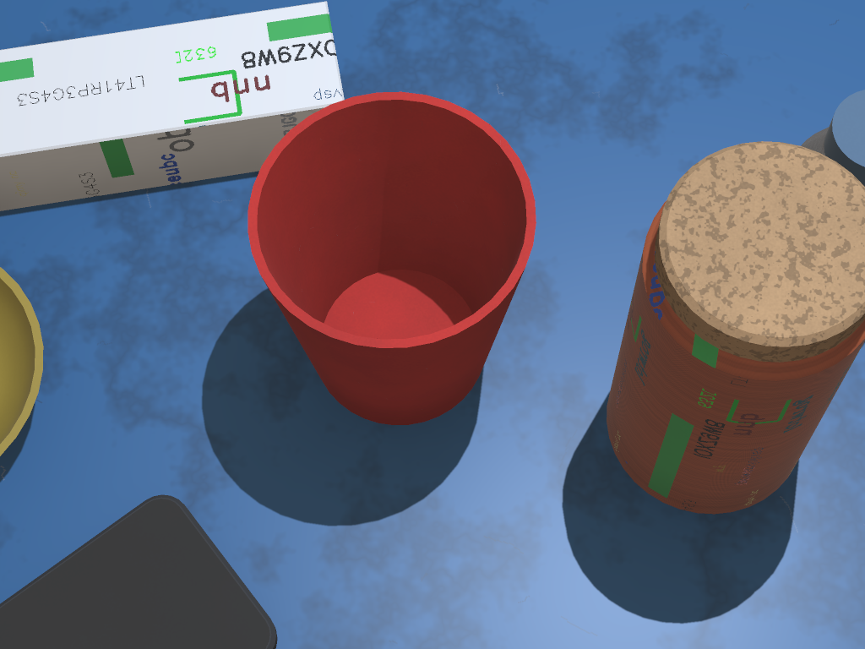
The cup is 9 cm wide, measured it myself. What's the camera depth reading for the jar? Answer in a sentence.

The depth is 47.9 cm.

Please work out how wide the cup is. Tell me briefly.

According to the information above, 9 cm.

